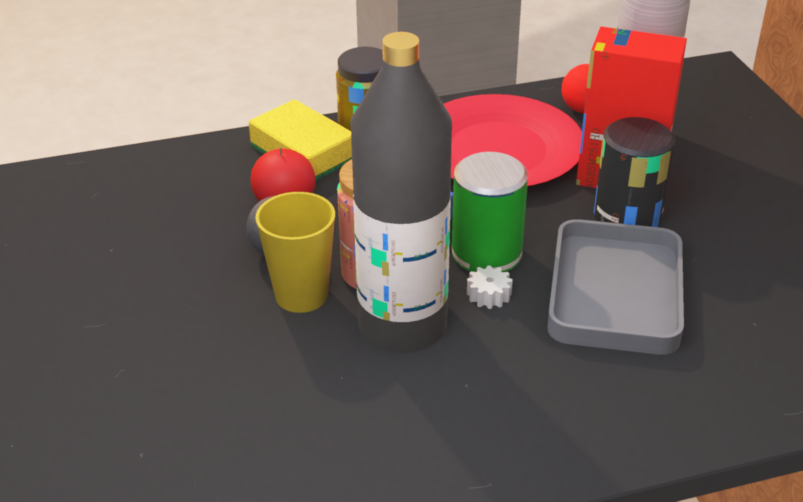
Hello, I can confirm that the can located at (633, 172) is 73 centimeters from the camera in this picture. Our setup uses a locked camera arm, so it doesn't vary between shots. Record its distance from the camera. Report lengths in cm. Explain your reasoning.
Depth = 73.0 cm (your figure)
So the depth is 73.0 cm.
